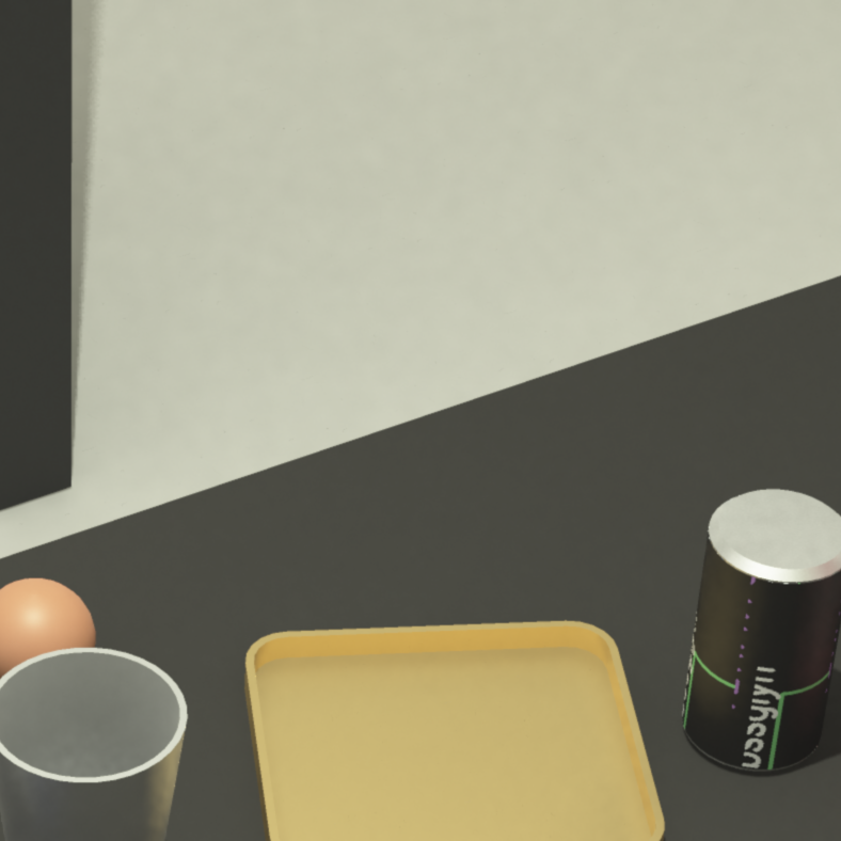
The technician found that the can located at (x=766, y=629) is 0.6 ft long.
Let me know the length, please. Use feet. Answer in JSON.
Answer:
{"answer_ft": 0.6}
